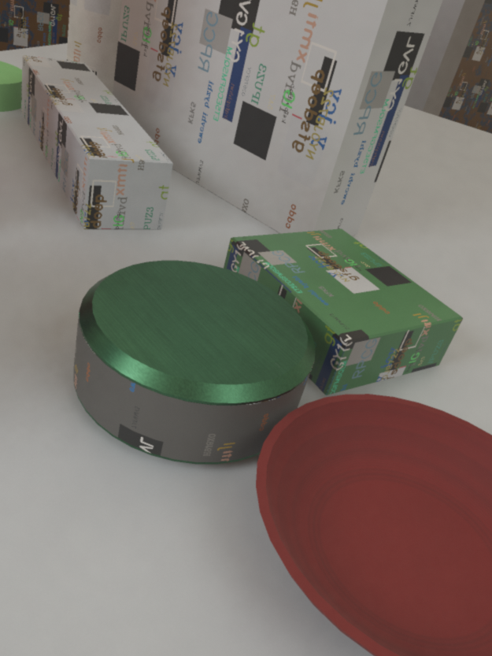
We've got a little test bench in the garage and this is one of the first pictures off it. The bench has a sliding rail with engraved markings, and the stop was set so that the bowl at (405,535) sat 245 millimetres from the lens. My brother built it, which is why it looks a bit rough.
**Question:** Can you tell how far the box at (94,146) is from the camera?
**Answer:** 395 millimetres.

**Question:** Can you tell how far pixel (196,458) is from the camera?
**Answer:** 248 millimetres.

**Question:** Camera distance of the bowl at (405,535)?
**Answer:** 245 millimetres.

